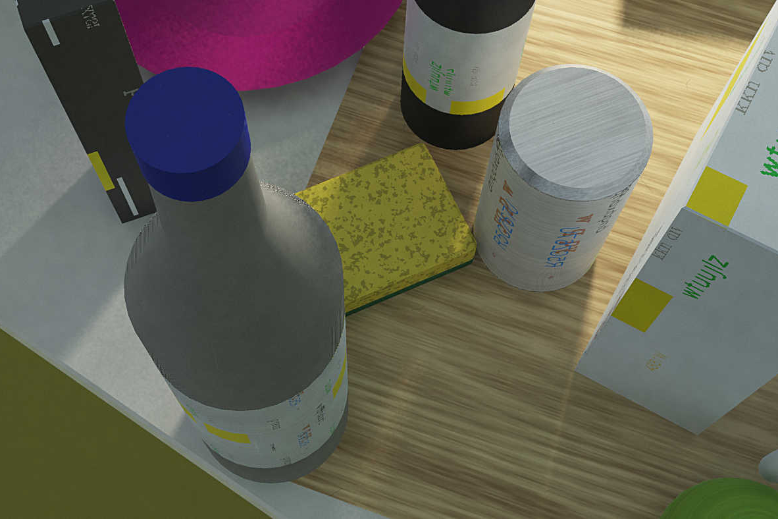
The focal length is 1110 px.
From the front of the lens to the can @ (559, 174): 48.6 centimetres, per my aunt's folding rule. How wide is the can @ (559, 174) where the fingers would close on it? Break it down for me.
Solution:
Depth = 48.6 cm (your figure)
Opposite edges: (493, 142), (620, 211)
Size in pixels = sqrt((620 - 493)^2 + (211 - 142)^2) = 145 px
Physical size = depth * size in pixels / focal length = 48.6 * 145 / 1110 = 6.3 cm
